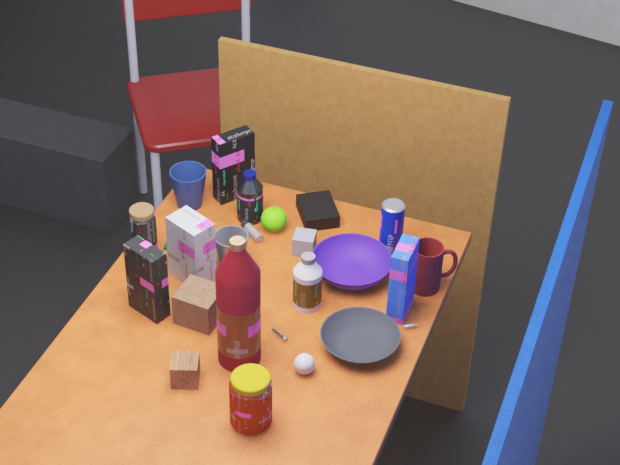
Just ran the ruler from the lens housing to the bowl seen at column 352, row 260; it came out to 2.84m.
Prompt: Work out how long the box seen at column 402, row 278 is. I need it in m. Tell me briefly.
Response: It's 0.21m long.

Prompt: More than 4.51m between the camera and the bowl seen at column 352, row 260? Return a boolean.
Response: false

